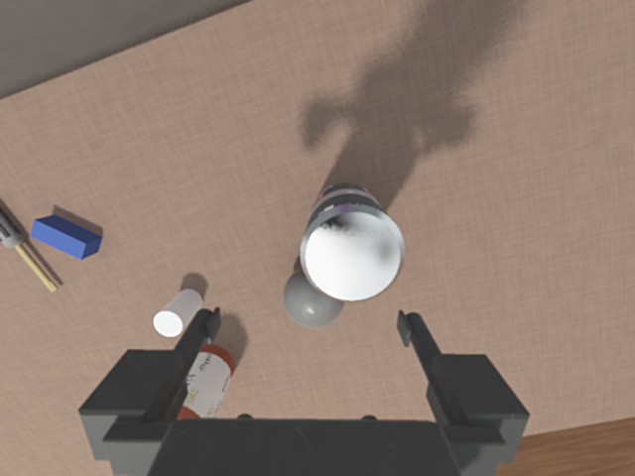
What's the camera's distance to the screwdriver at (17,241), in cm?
31.7

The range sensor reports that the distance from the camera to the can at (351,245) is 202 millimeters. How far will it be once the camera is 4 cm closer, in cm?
16.2

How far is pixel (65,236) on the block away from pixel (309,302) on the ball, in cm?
27.1

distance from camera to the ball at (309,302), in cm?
29.1

